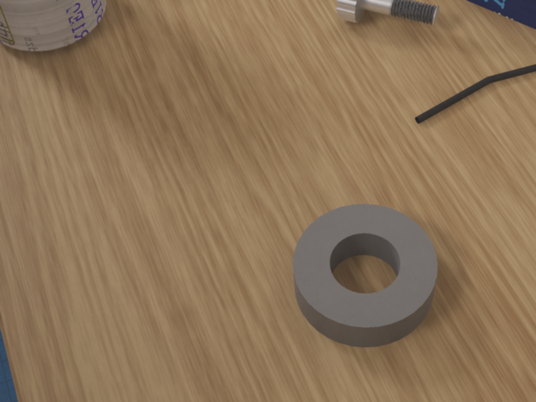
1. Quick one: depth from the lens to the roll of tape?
Its depth is about 400 mm.
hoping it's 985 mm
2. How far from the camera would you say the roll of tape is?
Close to 400 mm.
